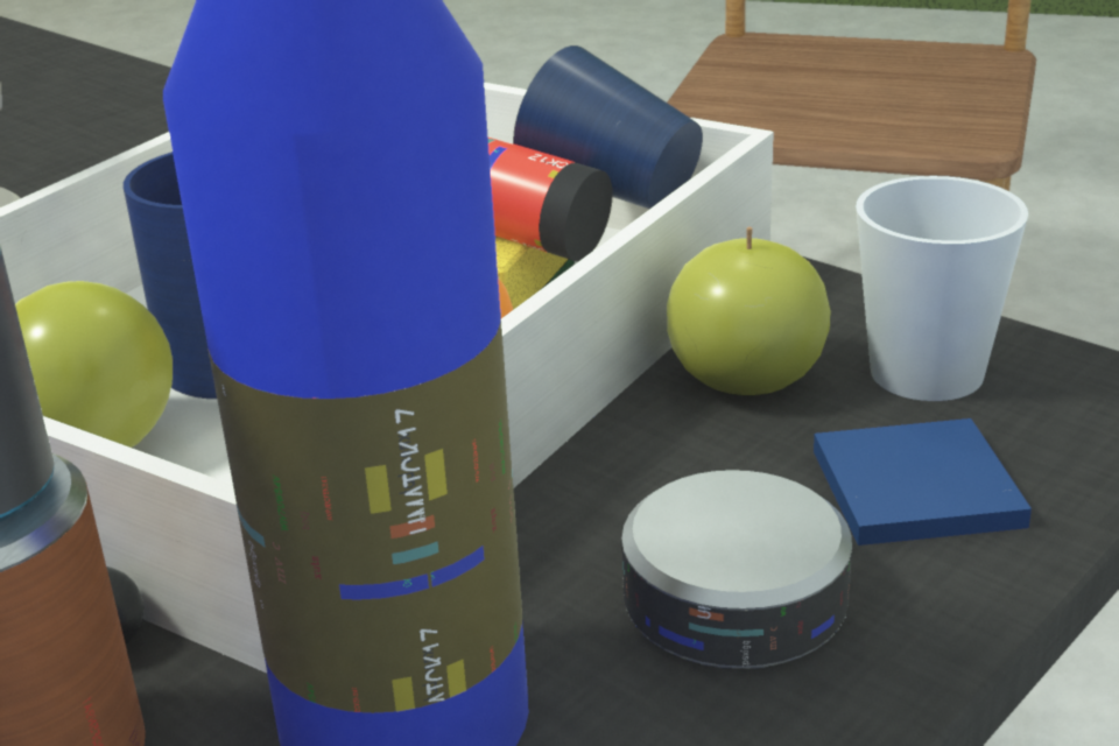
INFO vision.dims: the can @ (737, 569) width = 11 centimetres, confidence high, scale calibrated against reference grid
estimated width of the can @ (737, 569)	11 centimetres
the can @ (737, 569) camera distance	72.5 centimetres
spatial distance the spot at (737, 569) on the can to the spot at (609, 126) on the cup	39.7 centimetres
